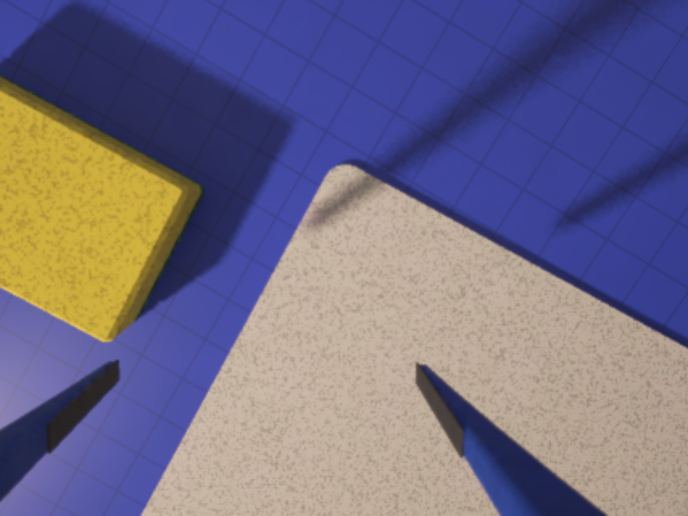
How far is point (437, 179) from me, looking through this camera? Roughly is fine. I'd say 0.17 m.
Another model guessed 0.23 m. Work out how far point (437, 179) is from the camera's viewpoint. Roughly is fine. Depth: 0.17 m.
